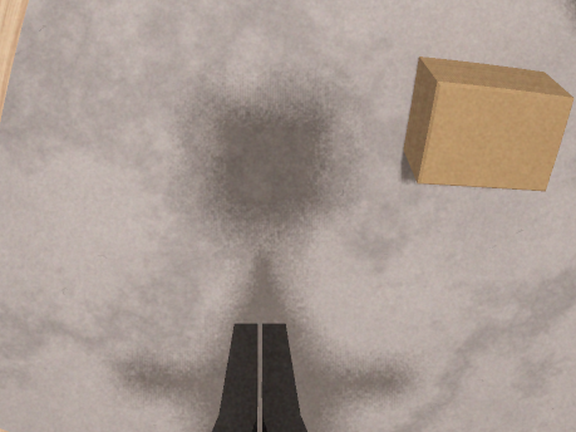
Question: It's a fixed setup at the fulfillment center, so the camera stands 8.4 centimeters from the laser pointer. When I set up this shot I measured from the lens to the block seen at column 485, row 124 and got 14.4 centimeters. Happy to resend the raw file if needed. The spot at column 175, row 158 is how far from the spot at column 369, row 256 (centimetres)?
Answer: 7.7 centimeters

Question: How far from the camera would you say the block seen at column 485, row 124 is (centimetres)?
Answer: 14.4 centimeters

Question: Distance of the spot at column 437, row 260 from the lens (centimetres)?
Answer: 20 centimeters

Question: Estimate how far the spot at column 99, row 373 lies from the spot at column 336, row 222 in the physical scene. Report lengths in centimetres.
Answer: 13.2 centimeters

